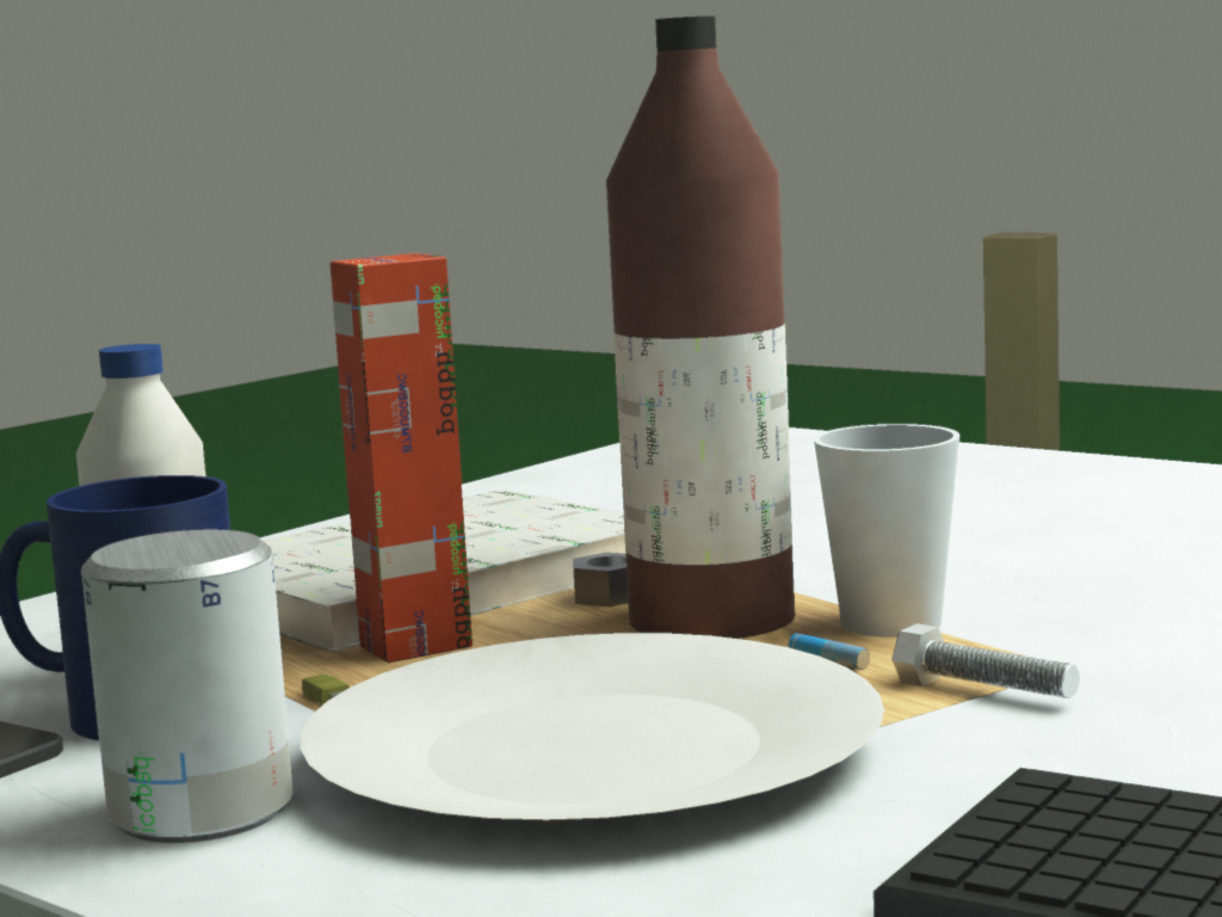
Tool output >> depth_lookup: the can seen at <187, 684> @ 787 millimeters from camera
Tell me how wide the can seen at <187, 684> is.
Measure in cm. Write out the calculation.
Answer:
Distance from the camera ~ 78.7 cm (given)
Edges: (94, 696), (282, 676)
Apparent size = sqrt((282 - 94)**2 + (696 - 676)**2) = 189 px
Focal length ~ 2000 px
Real size = distance from the camera * apparent size / focal length = 78.7 * 189 / 2000 = 7.4 cm
